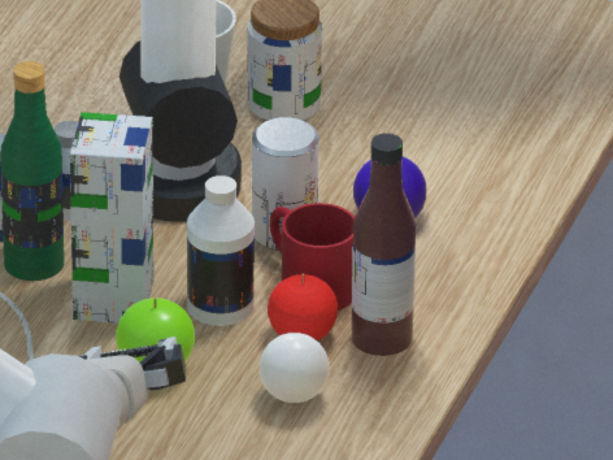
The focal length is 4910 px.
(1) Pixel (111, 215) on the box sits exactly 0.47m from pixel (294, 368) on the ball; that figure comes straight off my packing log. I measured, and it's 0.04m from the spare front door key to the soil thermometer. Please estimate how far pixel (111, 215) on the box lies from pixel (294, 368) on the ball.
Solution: 0.47m
